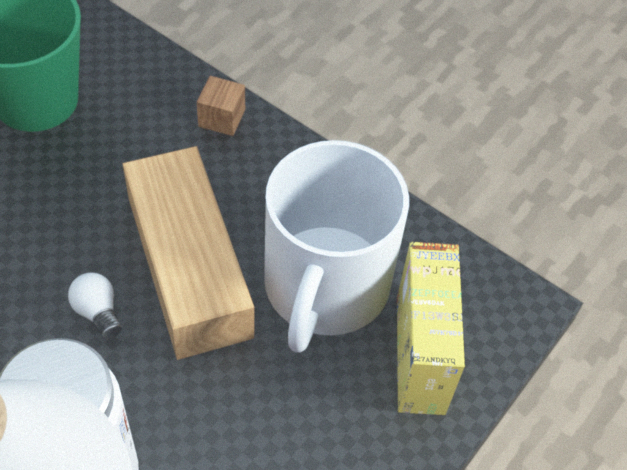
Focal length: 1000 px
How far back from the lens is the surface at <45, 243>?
66.1 cm.

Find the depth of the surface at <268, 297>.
64.5 cm.

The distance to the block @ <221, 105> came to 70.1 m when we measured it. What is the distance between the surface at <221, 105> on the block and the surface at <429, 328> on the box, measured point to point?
23.8 cm.

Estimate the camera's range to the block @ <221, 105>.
Roughly 70.1 cm. The 70.1 m figure must have the wrong number or unit.

